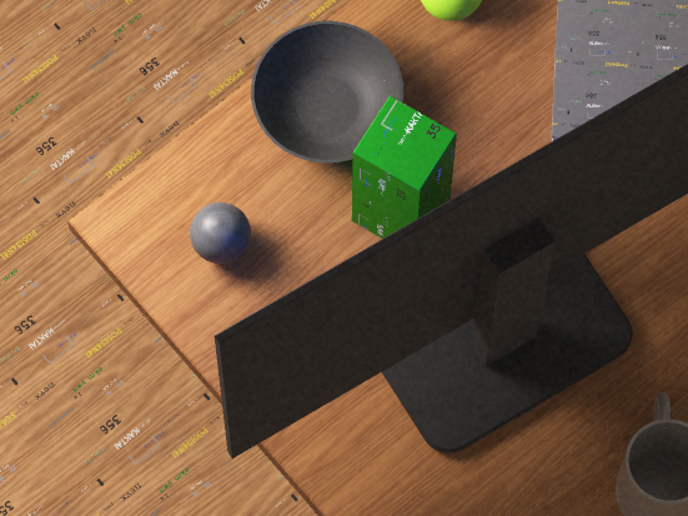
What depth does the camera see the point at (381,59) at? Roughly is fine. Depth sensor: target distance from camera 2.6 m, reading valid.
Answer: 2.6 m
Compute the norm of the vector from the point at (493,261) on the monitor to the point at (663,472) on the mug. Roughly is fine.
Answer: about 0.3 m
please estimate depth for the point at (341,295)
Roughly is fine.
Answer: about 2.2 m
